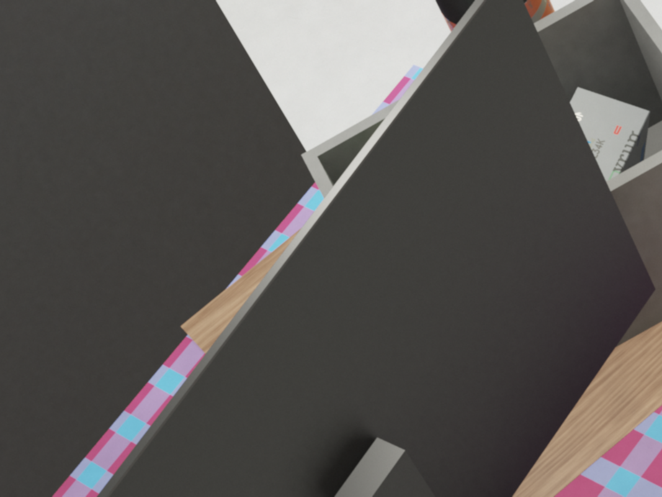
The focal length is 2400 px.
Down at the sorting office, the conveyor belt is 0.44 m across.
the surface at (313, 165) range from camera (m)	2
